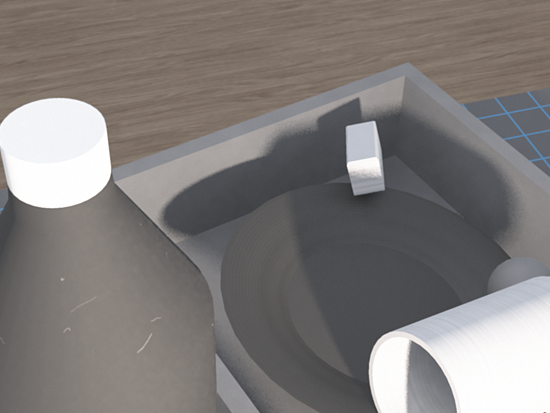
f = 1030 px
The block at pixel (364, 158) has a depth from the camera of 64 cm.
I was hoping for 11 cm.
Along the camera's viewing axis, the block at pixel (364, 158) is 64 cm out.
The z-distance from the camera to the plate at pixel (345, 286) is 61 cm.
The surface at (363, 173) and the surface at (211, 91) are 171 cm apart.
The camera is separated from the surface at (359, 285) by 61 cm.
